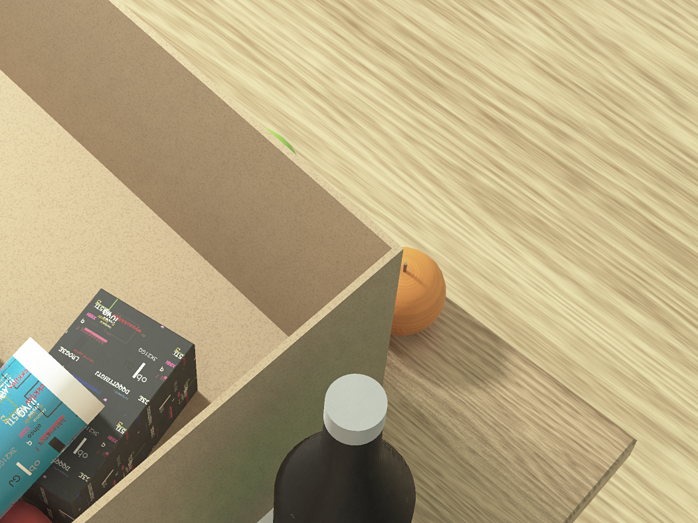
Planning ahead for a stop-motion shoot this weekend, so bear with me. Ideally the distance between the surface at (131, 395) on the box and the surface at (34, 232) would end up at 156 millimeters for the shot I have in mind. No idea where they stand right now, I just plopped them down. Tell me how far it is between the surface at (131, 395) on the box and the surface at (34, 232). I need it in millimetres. Around 190 millimeters, point to point.
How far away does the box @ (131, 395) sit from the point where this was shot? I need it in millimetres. It's 1058 millimeters away.
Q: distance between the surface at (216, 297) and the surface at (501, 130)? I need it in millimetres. Around 1263 millimeters, point to point.
